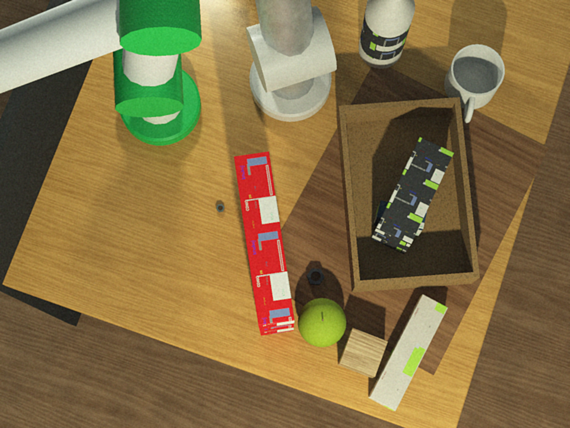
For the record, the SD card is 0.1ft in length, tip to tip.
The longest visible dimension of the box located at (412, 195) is 0.6ft.
